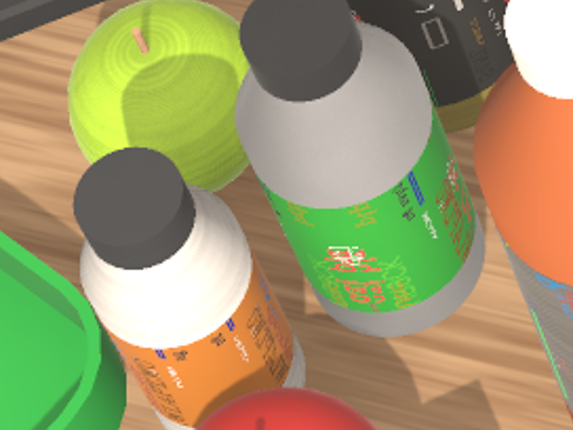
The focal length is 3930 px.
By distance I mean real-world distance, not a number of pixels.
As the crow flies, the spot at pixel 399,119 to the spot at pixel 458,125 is 10 centimetres.
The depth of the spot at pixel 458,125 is 114 centimetres.
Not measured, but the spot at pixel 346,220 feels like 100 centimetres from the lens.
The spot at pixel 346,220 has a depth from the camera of 106 centimetres.
